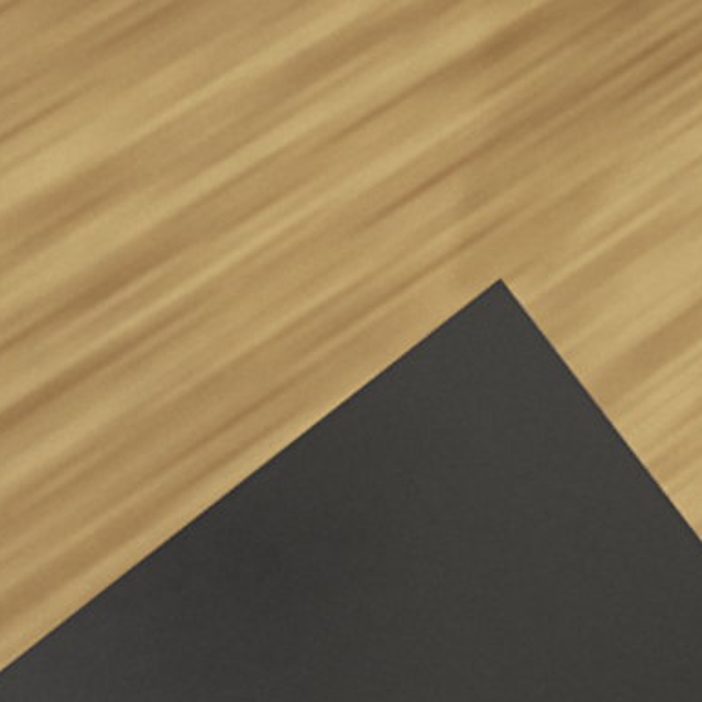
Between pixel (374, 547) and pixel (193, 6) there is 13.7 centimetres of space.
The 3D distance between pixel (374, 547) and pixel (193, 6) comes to 13.7 centimetres.
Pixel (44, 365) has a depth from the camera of 18.2 centimetres.
